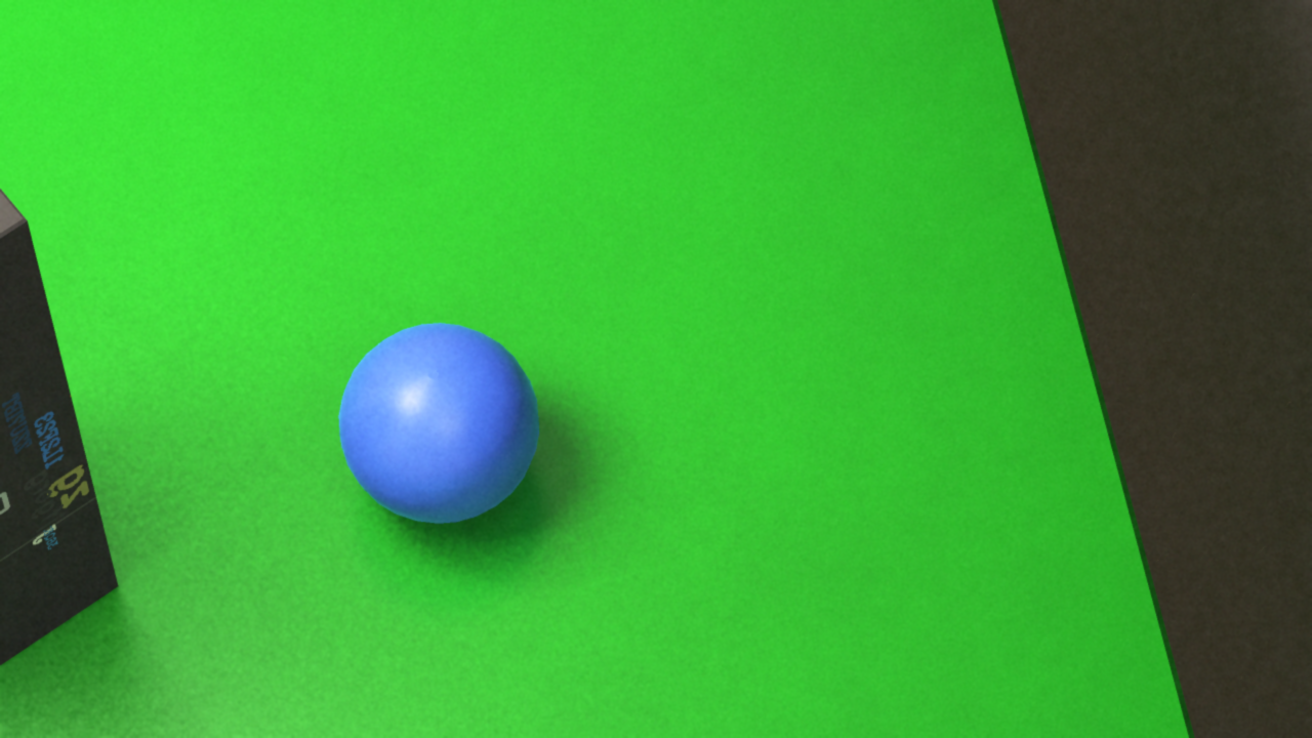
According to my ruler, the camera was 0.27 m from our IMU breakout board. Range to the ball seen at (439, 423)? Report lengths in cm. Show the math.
Physical size ≈ 5.6 cm
Edges: (344, 391), (533, 454)
Apparent size = √((533 − 344)² + (454 − 391)²) = 199 px
Focal length ≈ 5210 px
Distance = focal length × physical size / apparent size = 5210 × 5.6 / 199 = 146.6 cm
